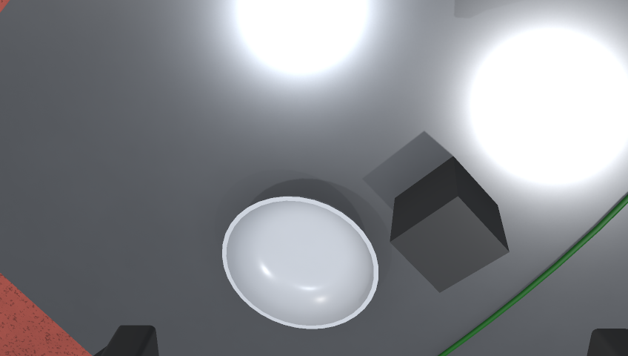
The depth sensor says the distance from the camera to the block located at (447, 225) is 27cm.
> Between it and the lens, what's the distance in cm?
27 cm.
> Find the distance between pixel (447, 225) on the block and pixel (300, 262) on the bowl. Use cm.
12.3 cm.
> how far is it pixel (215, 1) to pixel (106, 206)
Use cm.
17.5 cm.
